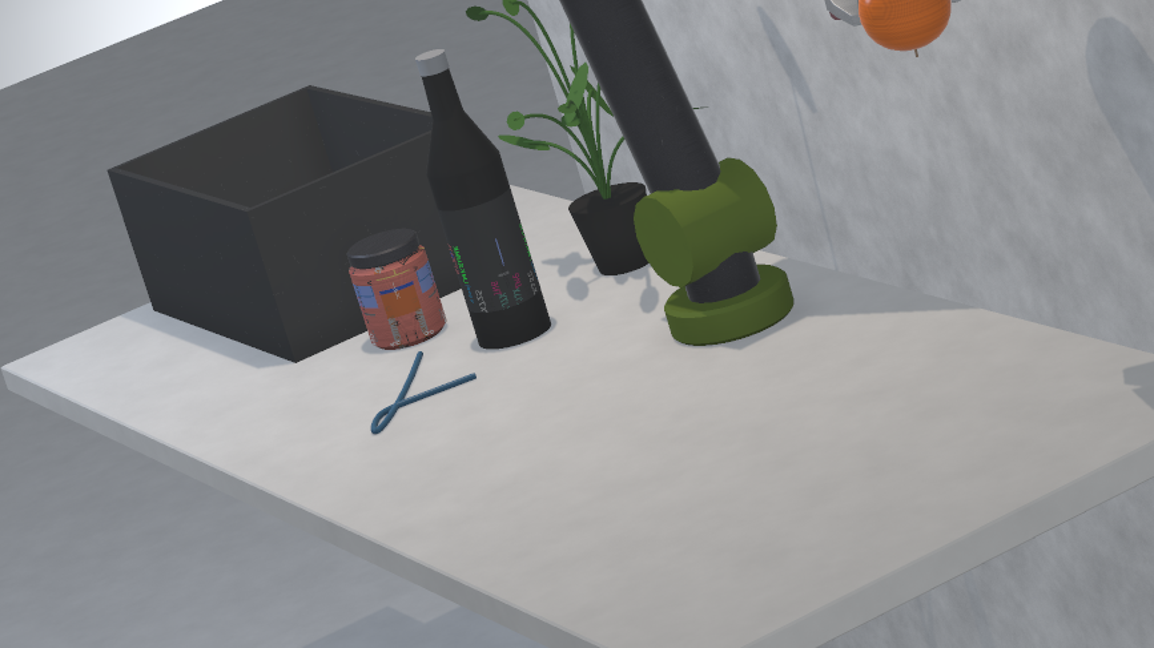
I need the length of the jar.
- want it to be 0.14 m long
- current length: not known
around 0.12 m
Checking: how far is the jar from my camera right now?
The camera is 4.06 m from the jar.
